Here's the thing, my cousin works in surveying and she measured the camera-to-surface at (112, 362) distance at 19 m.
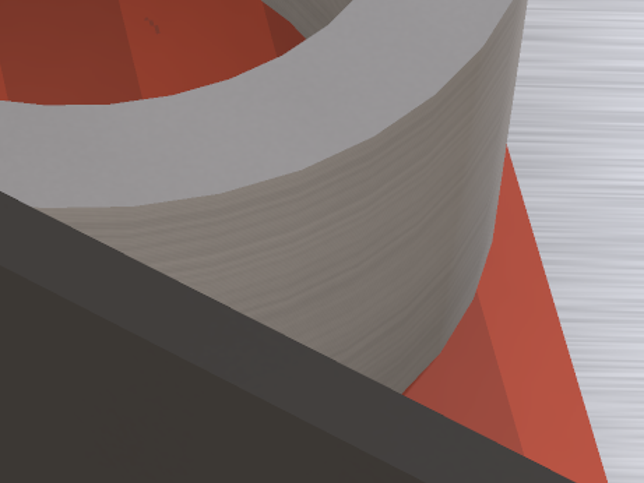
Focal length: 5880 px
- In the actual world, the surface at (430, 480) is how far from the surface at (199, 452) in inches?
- 0.9 inches
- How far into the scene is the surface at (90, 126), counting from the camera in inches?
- 23.7 inches
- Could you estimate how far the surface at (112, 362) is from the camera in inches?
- Roughly 19.3 inches. The 19 m figure must have the wrong number or unit.
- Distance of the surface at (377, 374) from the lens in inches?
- 25.1 inches
